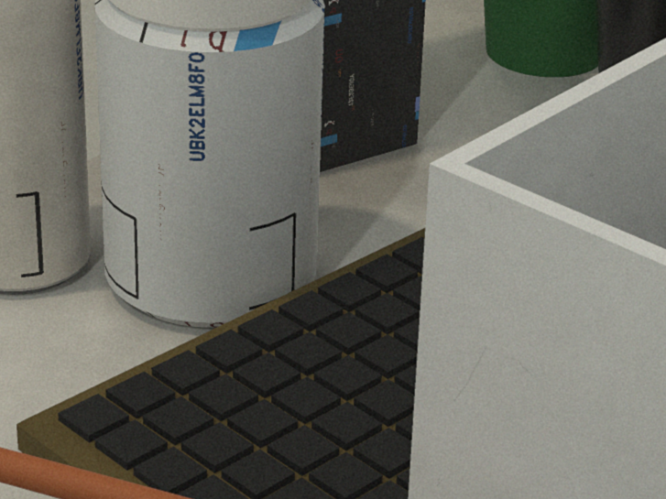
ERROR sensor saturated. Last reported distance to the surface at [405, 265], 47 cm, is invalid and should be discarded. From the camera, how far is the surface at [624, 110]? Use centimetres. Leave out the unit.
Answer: 46.5
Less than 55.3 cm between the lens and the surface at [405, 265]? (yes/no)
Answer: no
